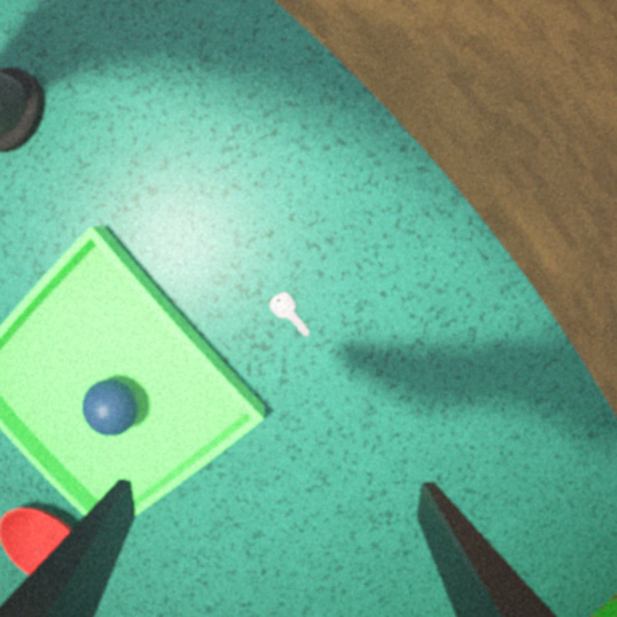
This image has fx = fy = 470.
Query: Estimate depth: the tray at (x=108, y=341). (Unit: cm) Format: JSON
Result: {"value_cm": 43.5}
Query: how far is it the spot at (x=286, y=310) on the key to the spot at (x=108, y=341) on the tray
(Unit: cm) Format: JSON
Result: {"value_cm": 18.1}
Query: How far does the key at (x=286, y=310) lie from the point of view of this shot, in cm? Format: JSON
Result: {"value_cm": 44.1}
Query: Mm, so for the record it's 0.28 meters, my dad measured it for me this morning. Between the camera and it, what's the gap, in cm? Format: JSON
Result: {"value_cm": 28}
